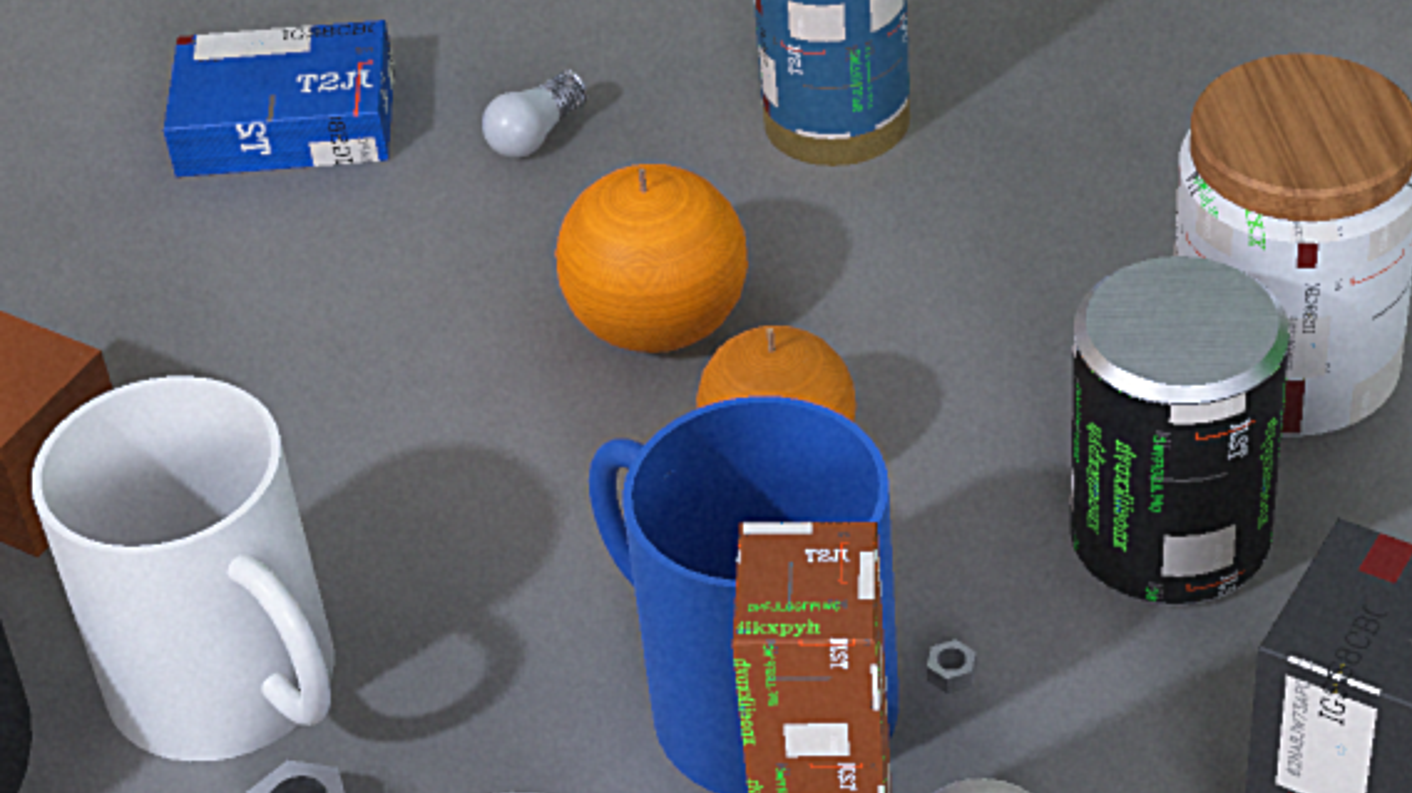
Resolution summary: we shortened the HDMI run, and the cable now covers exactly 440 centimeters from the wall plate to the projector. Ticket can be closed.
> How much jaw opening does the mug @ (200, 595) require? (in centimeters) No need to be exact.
It measures about 8 centimeters.
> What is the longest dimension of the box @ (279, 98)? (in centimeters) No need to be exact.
Probably 10 centimeters.
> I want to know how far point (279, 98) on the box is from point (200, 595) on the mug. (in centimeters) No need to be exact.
Looks like 35 centimeters.
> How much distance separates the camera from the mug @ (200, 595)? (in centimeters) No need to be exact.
Somewhere near 98 centimeters.
